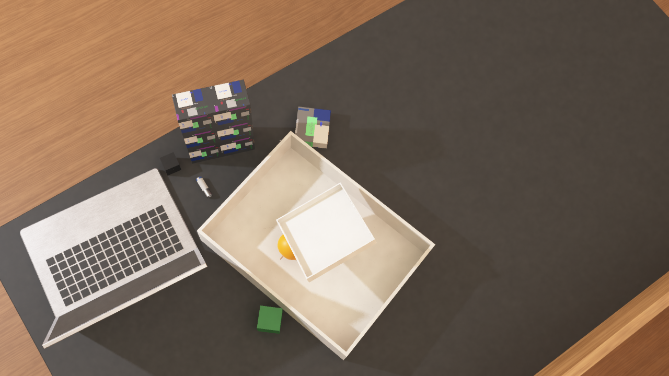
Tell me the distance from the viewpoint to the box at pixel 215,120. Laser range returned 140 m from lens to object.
140 m can't be right. It looks like about 136 centimeters.
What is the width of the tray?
16 centimeters
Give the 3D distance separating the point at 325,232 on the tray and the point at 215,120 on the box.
32 centimeters
